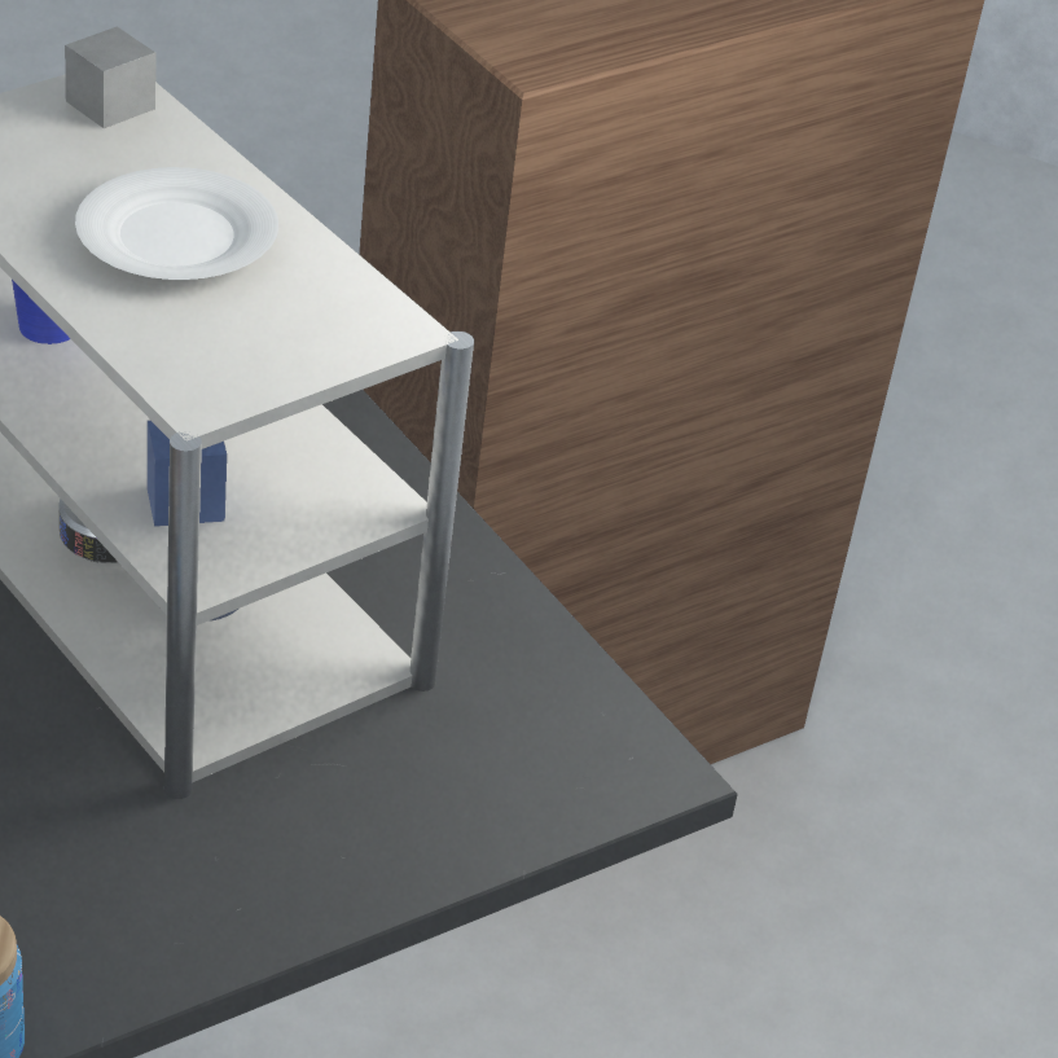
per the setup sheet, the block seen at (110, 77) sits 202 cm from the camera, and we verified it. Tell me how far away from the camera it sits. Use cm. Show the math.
Distance ~ 202.0 cm (your figure)
No estimate is needed, so the answer is 202.0 cm.
